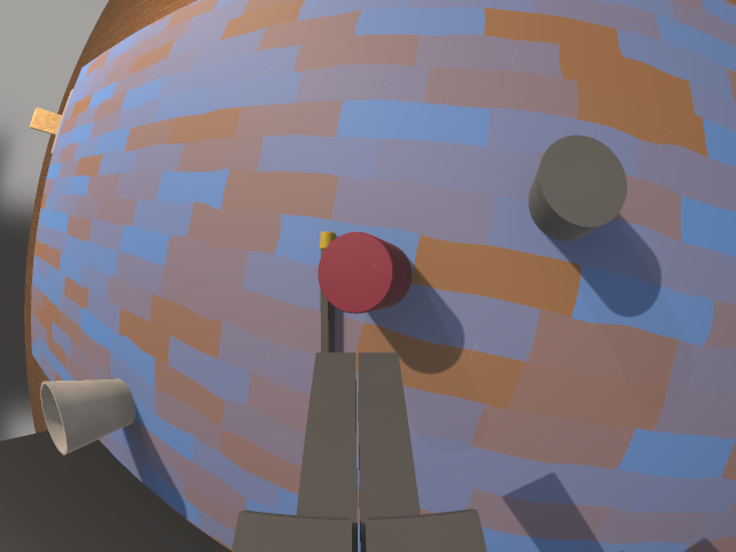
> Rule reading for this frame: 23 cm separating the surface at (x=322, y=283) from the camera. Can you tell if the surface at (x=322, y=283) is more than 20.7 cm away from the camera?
yep
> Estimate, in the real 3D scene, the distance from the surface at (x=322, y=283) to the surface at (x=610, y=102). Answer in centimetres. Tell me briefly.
Straight line: 27.6 cm.
